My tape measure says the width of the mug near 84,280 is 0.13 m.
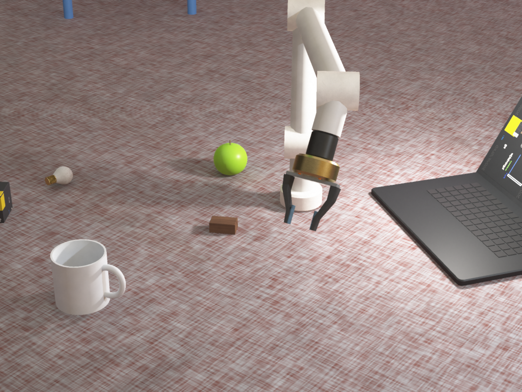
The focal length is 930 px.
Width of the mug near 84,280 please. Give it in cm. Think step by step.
Physical size = 13.0 cm (from the question)
Answer: 13.0 cm
